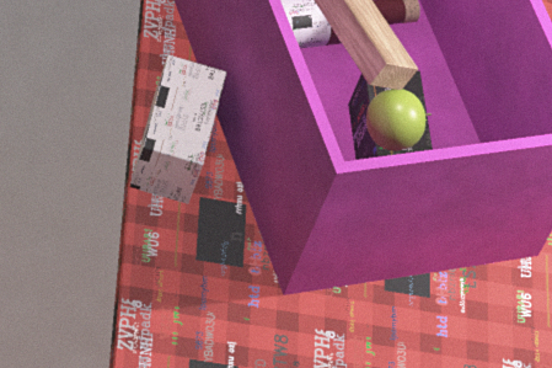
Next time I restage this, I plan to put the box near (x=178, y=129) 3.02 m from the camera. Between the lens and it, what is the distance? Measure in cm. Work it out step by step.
Physical size ≈ 14.5 cm
Opposite edges: (160, 195), (196, 64)
Size in the image = √((196 − 160)² + (195 − 64)²) = 136 px
Focal length ≈ 2790 px
Distance from the camera = focal length × physical size / size in the image = 2790 × 14.5 / 136 = 297.5 cm
